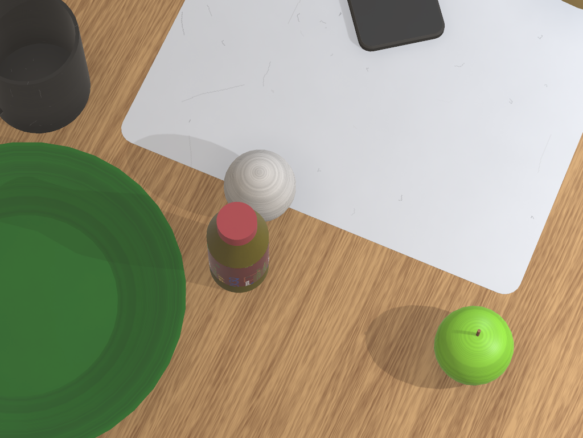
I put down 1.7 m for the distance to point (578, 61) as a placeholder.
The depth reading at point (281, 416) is 1.38 m.
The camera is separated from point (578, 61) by 1.49 m.
